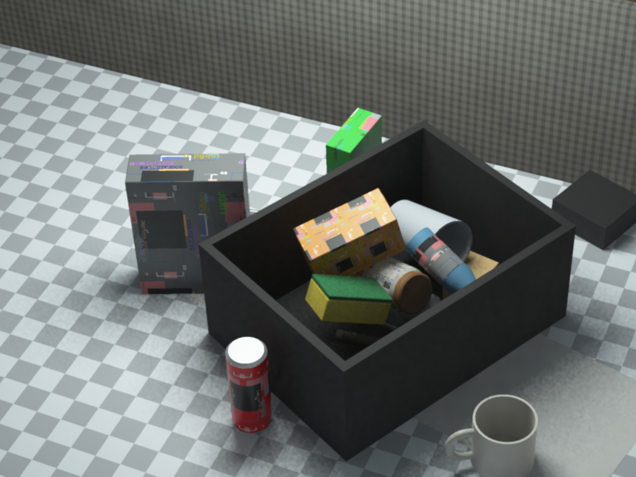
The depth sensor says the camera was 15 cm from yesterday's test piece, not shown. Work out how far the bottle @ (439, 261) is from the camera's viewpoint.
About 202 cm

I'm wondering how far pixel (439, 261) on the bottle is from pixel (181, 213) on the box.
About 36 cm

